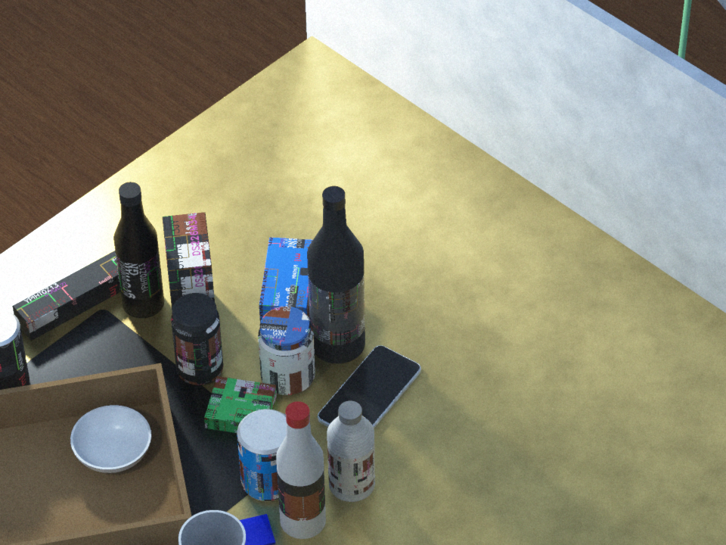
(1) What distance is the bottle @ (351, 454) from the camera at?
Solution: I'd say 314 cm.
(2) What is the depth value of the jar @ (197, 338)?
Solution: The camera is 327 cm from the jar @ (197, 338).
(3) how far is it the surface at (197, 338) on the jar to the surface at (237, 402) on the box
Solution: 10 cm
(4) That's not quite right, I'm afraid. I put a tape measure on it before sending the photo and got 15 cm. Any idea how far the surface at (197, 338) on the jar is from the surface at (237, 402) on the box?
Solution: I'll go with the given 15 cm.
